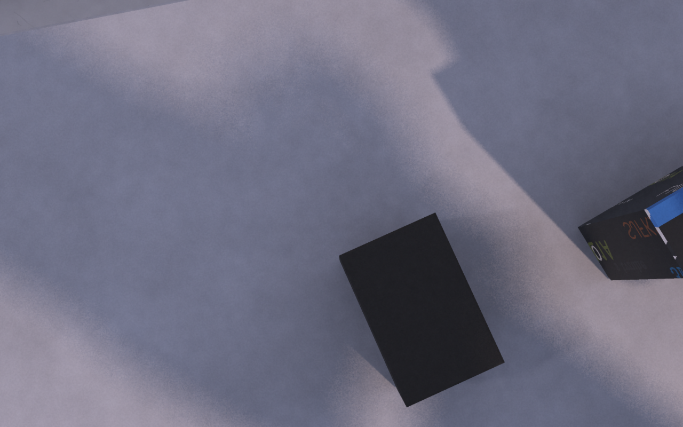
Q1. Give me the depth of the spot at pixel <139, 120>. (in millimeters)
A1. 337 mm.

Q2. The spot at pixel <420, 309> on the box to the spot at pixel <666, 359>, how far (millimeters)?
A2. Close to 128 mm.

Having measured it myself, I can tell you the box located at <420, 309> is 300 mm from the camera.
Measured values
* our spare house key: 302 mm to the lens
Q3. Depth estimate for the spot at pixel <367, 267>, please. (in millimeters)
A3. Depth: 302 mm.

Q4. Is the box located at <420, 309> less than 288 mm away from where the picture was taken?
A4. nope

